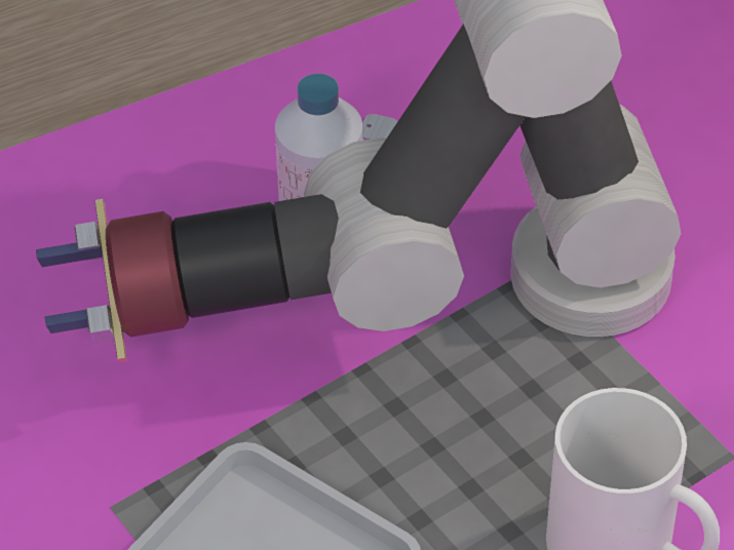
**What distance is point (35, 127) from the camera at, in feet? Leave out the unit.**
9.8

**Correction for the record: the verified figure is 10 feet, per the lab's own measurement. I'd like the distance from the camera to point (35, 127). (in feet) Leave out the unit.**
10

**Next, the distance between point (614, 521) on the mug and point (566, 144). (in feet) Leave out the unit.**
0.9

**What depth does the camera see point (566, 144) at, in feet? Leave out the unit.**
5.4

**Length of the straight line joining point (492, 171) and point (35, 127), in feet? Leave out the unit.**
4.2

